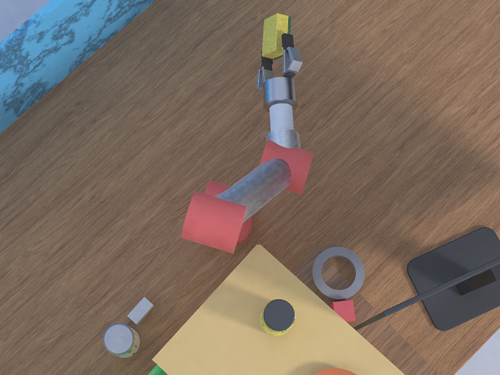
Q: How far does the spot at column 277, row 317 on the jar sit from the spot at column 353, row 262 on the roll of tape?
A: 41 centimetres
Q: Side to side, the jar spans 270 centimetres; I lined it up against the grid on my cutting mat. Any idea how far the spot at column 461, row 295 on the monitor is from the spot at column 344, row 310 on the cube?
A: 26 centimetres
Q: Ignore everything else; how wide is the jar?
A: It looks closer to 7 centimetres, so I'd double-check that 270 centimetres.
